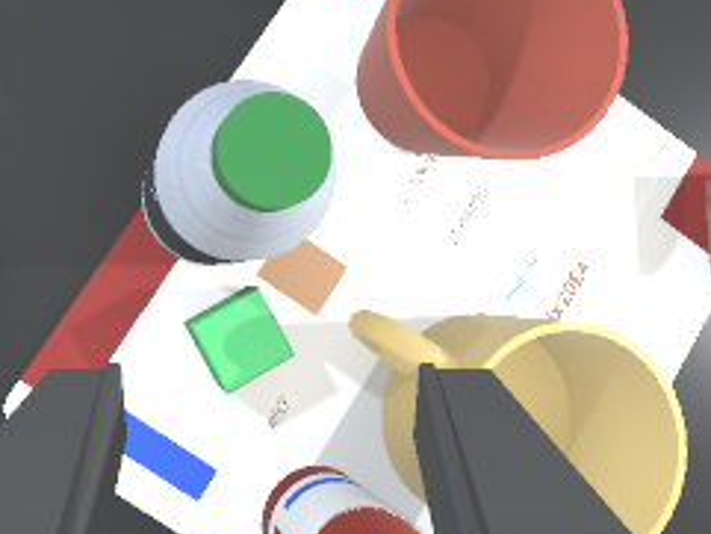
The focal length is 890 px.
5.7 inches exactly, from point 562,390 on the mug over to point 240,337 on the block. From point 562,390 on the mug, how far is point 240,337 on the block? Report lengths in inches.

5.7 inches.

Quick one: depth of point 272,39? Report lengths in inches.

14 inches.

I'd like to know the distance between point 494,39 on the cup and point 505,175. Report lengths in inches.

2.3 inches.

